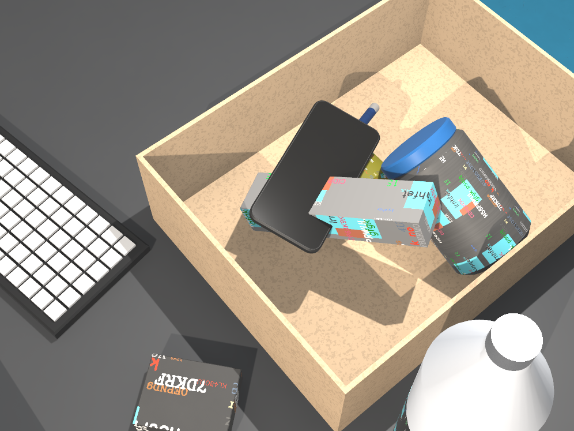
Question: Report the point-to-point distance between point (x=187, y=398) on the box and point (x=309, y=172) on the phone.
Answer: About 24 cm

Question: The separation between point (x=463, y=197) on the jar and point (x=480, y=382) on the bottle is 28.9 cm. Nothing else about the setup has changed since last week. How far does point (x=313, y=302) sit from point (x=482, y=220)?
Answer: About 18.7 cm

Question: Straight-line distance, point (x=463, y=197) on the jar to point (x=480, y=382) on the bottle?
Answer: 28.9 cm

